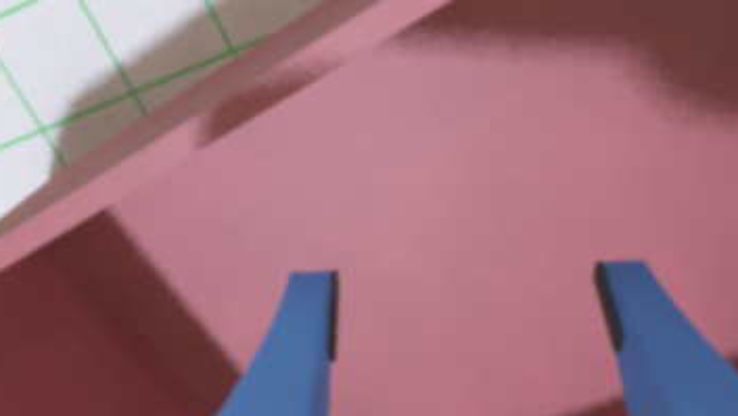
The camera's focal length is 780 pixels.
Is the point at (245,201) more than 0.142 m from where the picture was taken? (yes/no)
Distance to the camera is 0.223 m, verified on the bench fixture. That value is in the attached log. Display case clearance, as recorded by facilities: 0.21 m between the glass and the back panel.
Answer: yes
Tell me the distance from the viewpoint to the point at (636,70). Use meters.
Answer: 0.186 m
